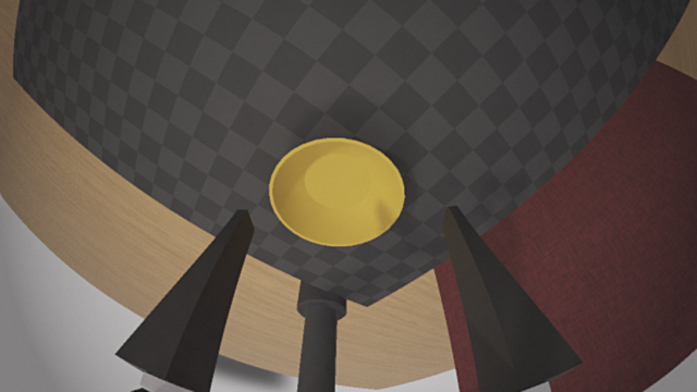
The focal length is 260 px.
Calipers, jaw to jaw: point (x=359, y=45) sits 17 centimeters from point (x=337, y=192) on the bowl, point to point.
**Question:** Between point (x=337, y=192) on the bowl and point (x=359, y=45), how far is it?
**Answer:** 17 centimeters

